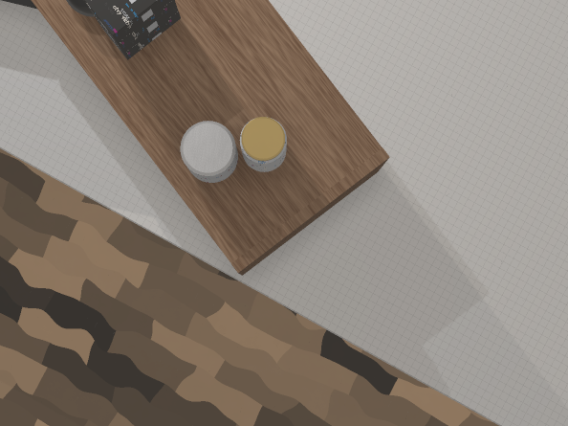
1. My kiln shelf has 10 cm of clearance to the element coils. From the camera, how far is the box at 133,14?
167 cm.
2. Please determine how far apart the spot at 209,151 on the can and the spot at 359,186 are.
39 cm.
